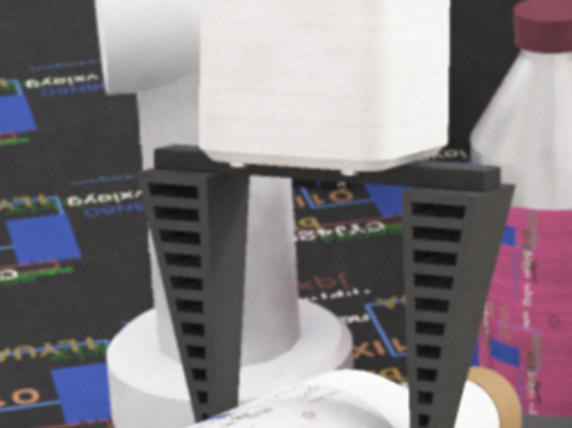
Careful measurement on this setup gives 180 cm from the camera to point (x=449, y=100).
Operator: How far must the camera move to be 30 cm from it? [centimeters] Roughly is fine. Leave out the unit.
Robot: 150
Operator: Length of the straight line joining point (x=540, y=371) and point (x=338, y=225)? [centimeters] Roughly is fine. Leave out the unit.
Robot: 30
